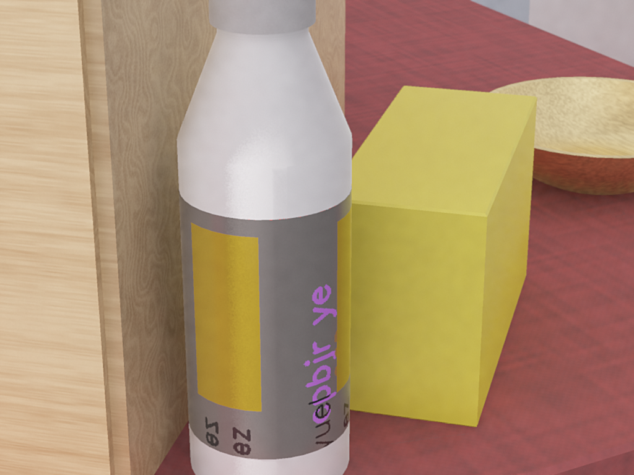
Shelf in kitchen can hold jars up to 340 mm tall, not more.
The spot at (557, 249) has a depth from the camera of 613 mm.
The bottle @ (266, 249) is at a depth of 407 mm.
